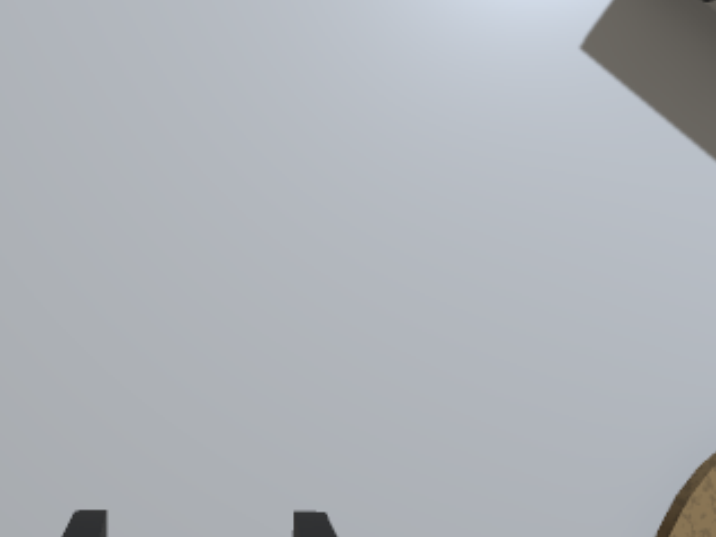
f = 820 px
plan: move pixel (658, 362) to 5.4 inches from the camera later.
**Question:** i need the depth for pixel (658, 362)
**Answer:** 7.6 inches.

